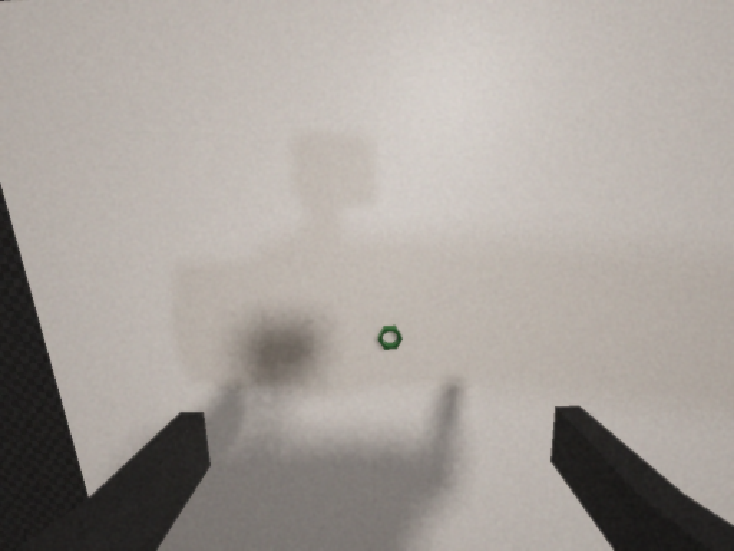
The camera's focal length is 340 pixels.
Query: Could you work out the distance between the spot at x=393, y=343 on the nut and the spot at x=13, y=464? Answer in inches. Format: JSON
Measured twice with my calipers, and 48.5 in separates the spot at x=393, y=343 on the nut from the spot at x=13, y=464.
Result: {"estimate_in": 48.5}
